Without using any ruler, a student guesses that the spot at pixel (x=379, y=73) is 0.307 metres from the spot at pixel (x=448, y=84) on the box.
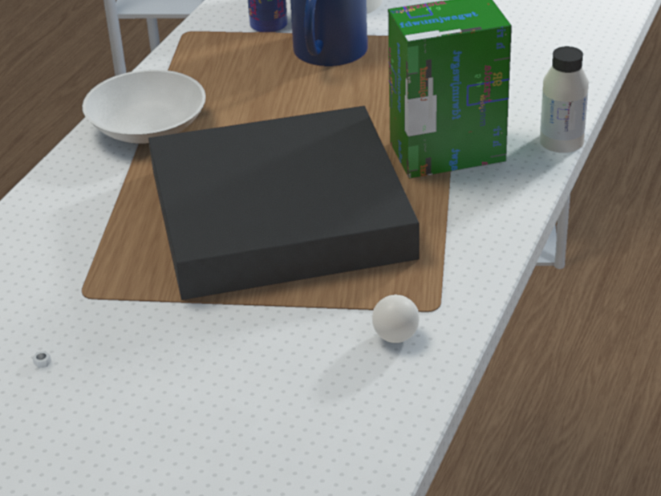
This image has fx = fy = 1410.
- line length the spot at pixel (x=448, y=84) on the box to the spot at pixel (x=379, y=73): 0.227 metres
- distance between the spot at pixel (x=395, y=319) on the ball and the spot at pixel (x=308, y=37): 0.44 metres
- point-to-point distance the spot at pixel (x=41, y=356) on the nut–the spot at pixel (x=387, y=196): 0.336 metres
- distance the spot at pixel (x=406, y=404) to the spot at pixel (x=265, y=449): 0.12 metres
